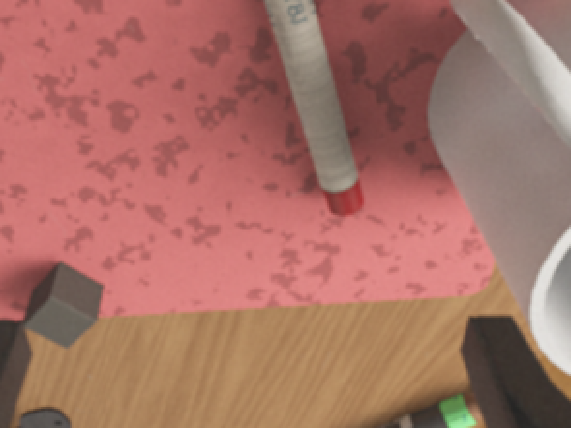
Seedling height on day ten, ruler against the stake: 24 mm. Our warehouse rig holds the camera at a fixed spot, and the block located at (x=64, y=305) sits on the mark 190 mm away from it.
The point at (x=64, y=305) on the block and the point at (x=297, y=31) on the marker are 105 mm apart.
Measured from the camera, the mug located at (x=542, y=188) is 123 mm away.
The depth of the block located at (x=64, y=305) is 190 mm.
